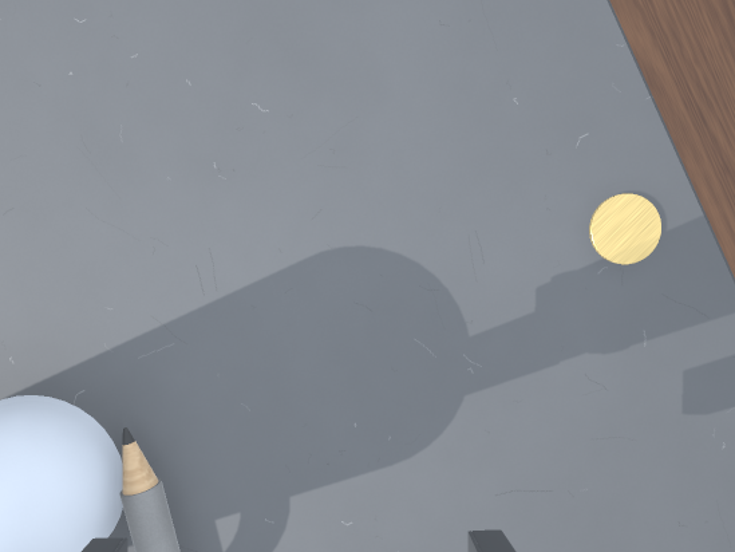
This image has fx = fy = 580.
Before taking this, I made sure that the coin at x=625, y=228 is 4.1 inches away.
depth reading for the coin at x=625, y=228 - 4.1 inches.
